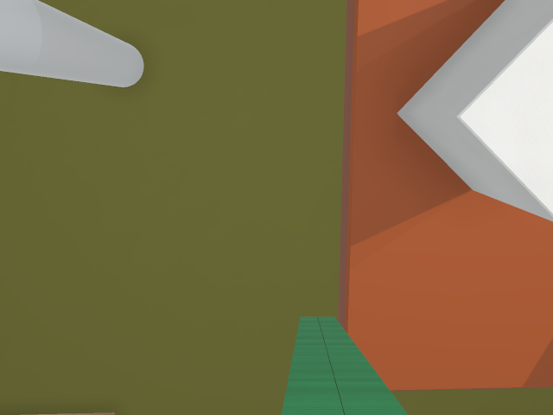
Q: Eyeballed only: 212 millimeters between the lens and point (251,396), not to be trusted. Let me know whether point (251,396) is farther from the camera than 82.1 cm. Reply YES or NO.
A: YES
